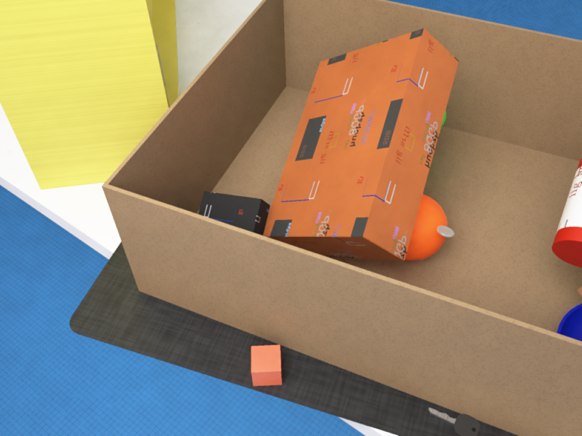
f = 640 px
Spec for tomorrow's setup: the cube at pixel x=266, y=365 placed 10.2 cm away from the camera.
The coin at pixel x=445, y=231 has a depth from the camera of 67.4 cm.
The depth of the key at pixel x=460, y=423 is 60.3 cm.
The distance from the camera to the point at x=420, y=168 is 63.1 cm.
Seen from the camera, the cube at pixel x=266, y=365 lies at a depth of 61.9 cm.
